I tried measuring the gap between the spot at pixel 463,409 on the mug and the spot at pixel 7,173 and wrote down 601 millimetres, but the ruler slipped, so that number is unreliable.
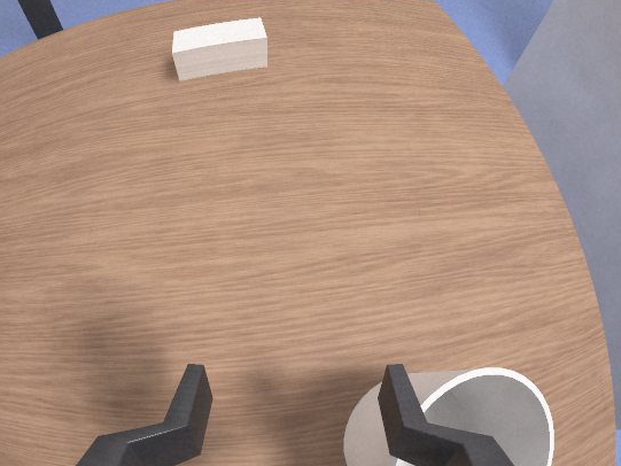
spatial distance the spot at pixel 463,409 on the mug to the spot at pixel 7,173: 458 millimetres
